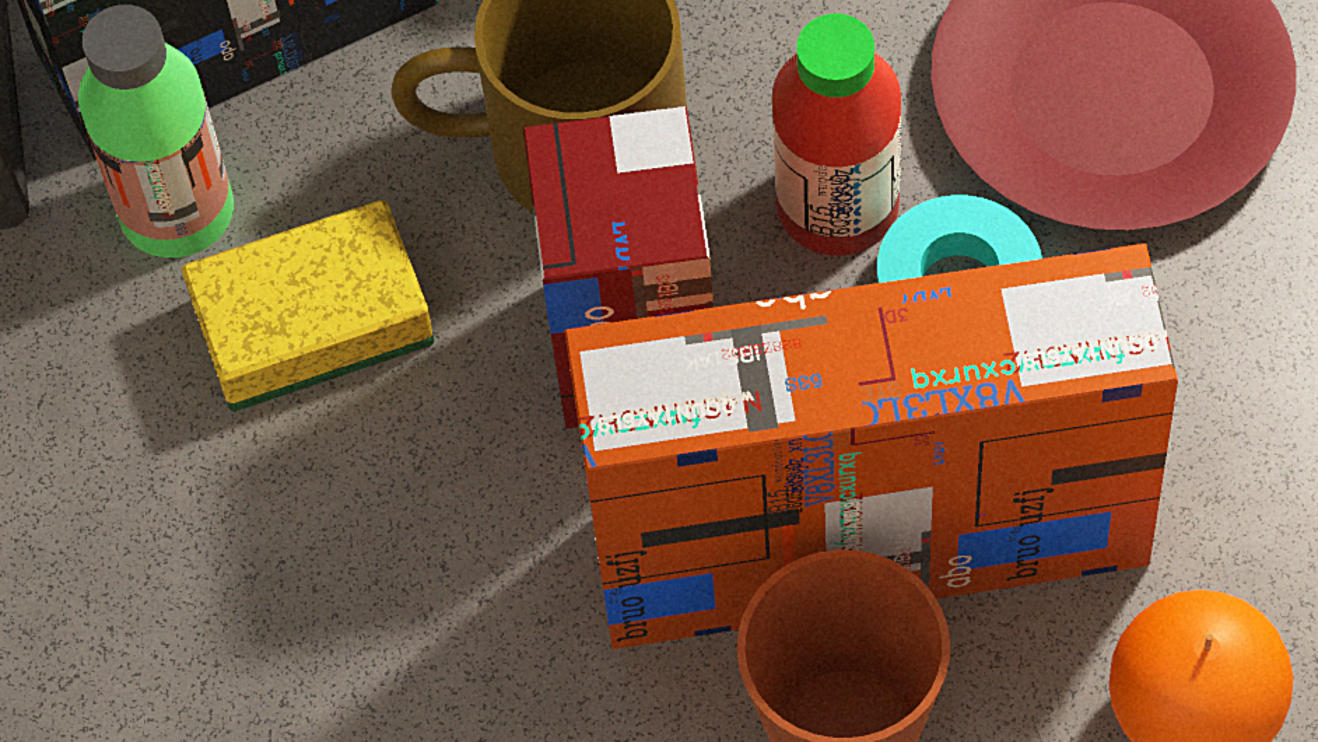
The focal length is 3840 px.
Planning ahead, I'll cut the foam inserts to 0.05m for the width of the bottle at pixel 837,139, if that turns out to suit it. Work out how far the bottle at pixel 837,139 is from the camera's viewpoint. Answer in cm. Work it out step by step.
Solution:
Physical size ≈ 5.0 cm
Opposite edges: (773, 135), (900, 135)
Size in pixels = 900 - 773 = 127 px
Distance = focal length * physical size / size in pixels = 3840 * 5.0 / 127 = 151.2 cm
